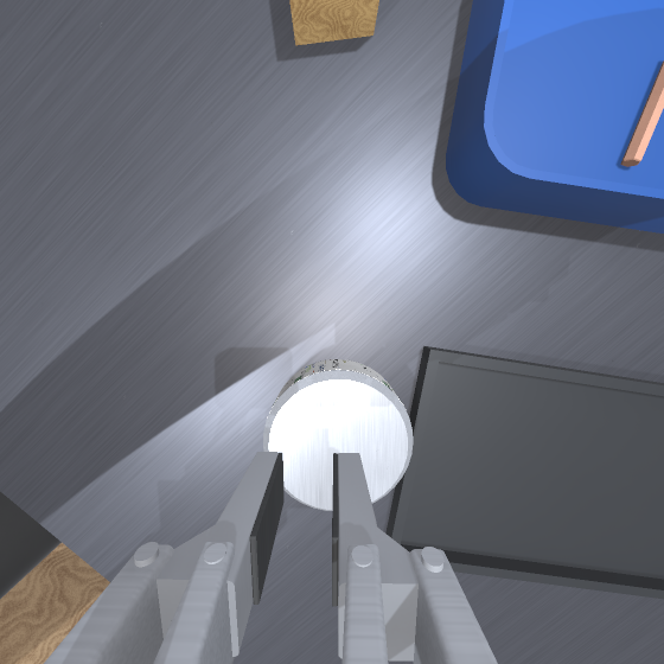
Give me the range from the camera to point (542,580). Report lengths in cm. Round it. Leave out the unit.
19
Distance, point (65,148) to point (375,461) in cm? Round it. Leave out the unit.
26
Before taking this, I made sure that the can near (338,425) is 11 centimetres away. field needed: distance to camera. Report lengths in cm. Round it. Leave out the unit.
11
